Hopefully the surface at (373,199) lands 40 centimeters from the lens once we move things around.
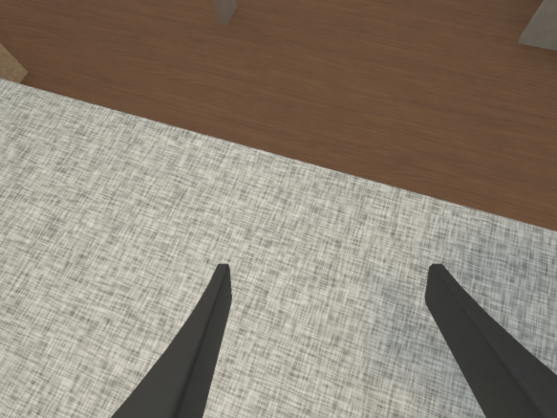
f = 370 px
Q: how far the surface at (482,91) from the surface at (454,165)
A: 36.2 centimeters.
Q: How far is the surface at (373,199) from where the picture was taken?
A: 36.4 centimeters.
